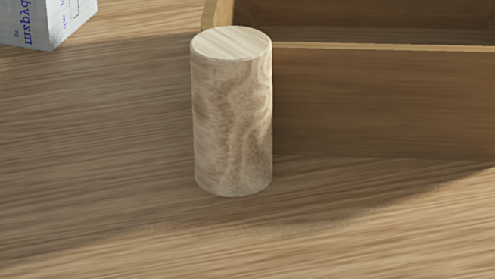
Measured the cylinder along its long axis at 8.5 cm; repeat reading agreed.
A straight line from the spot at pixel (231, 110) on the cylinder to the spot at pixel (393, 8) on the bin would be 21.8 cm long.
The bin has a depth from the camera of 86.8 cm.
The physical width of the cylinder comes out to 3.9 cm.
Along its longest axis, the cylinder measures 8.5 cm.
